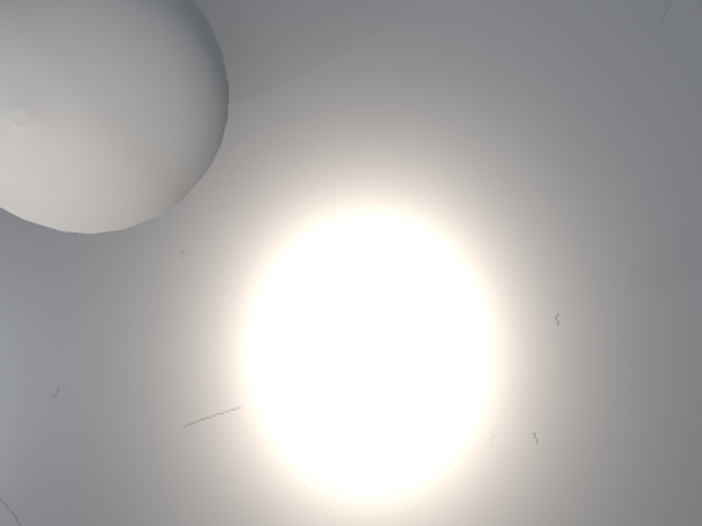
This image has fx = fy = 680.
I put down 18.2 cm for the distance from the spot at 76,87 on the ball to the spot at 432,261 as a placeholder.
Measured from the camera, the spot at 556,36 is 11 cm away.
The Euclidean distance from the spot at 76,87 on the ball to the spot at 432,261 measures 7 cm.
